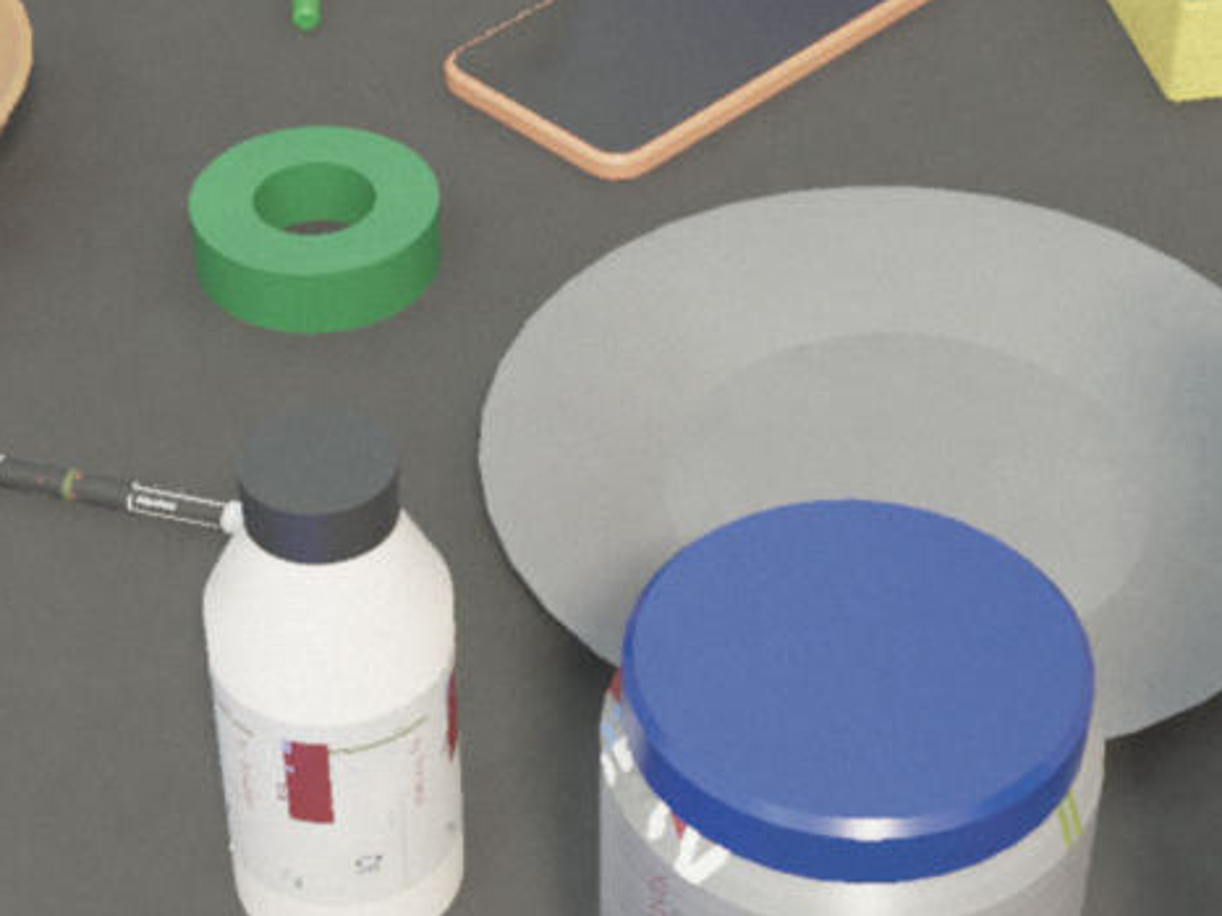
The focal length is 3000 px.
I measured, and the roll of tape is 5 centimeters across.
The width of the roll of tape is 5 centimeters.
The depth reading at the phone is 69.3 centimeters.
